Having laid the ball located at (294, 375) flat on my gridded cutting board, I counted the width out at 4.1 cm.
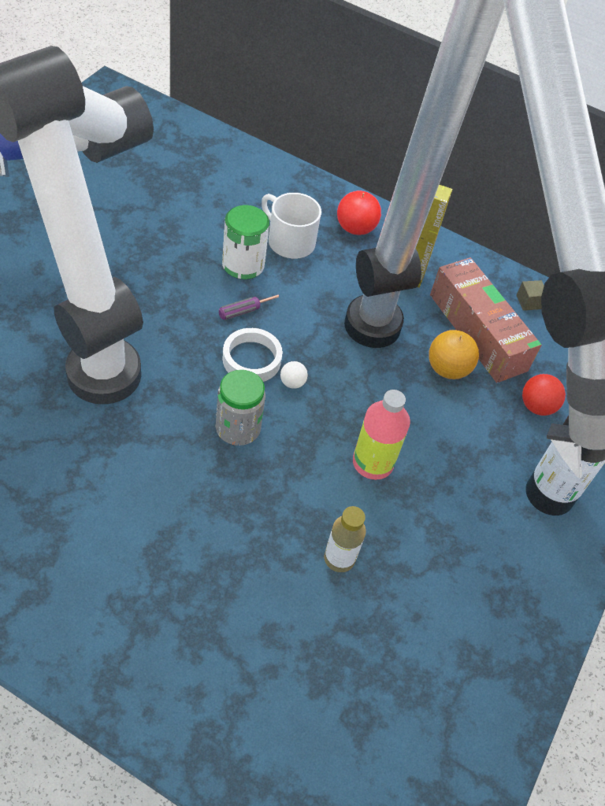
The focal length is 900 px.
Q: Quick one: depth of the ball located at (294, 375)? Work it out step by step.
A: True span ≈ 4.1 cm (given)
Opposite edges: (280, 375), (306, 375)
Span in the image = 306 - 280 = 26 px
Depth = focal length × true span / span in the image = 900 × 4.1 / 26 = 141.9 cm
